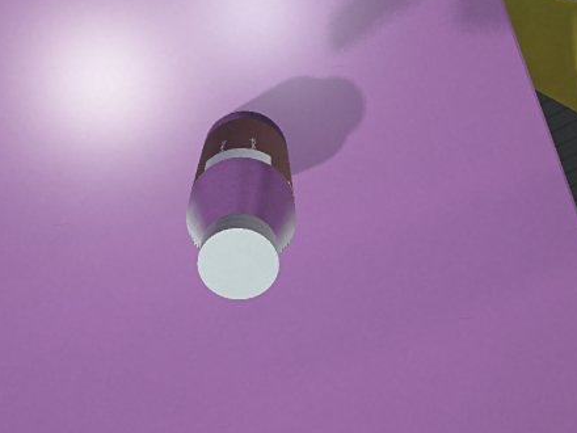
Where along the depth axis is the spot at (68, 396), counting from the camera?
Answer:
0.405 meters
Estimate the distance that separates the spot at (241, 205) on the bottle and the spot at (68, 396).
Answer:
0.254 meters
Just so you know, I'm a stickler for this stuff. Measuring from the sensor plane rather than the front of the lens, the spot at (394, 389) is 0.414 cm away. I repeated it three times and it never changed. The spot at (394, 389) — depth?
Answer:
It looks closer to 0.414 meters, so I'd double-check that 0.414 cm.
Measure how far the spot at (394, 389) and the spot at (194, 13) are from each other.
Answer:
0.276 meters
